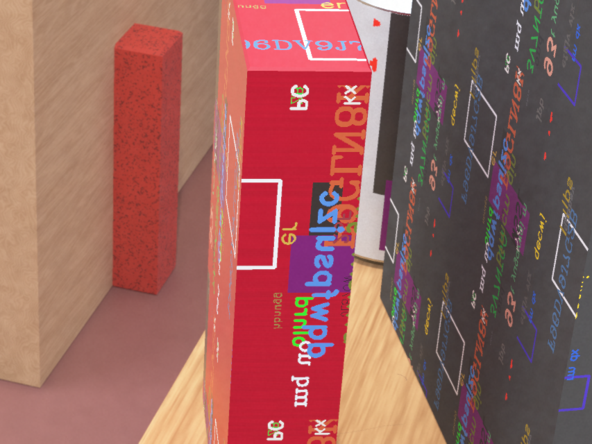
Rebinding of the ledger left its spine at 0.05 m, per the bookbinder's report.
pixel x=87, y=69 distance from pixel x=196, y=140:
0.51 m
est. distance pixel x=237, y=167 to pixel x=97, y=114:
1.45 m
